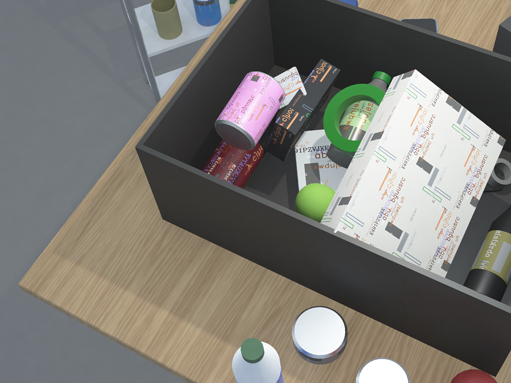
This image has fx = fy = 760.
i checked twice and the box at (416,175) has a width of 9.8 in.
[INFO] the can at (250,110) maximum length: 6.2 in
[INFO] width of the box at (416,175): 9.8 in
